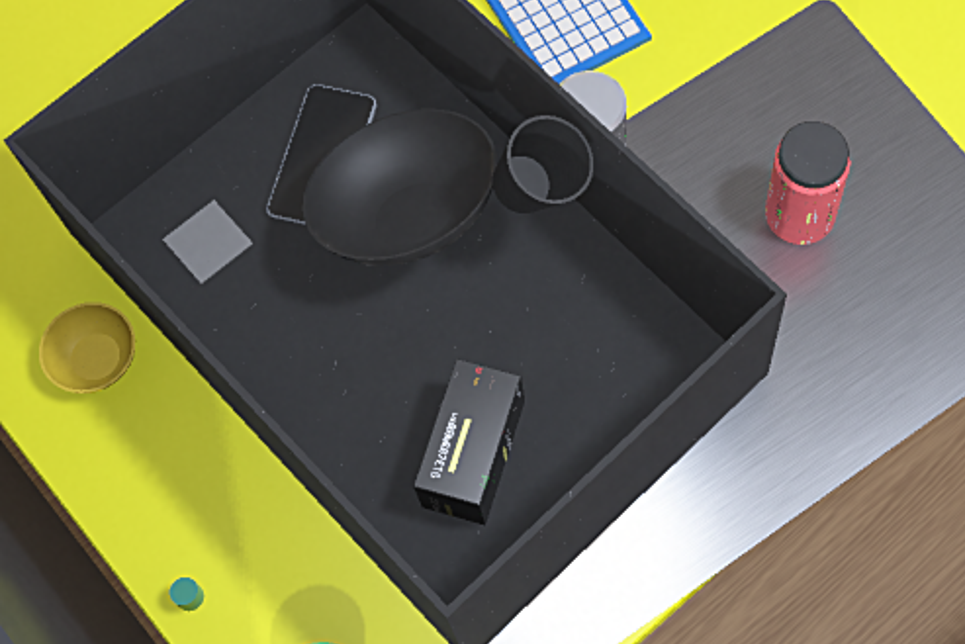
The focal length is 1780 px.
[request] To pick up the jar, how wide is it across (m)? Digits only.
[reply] 0.07
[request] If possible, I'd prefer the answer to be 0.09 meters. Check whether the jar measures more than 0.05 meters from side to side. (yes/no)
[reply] Yes
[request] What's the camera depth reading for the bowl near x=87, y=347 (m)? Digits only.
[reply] 1.76
